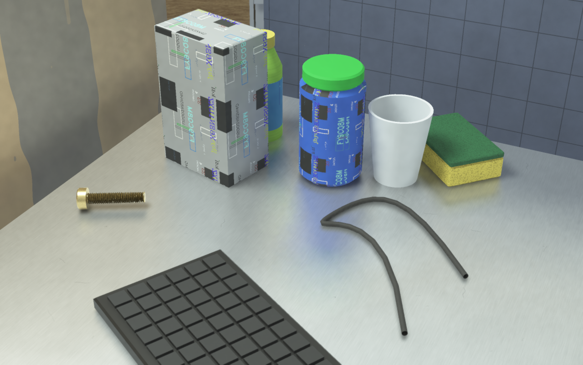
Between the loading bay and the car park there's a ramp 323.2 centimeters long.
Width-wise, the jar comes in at 6.8 centimeters.
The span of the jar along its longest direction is 14.1 centimeters.
